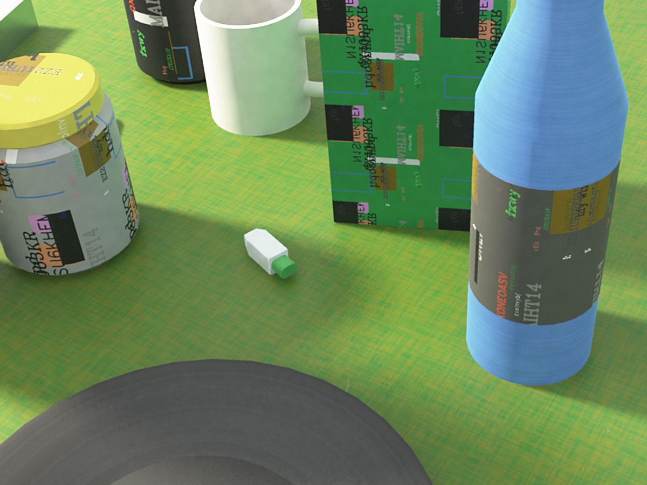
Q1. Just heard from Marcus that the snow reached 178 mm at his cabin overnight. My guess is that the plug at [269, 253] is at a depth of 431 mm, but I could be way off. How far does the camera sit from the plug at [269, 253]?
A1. 526 mm

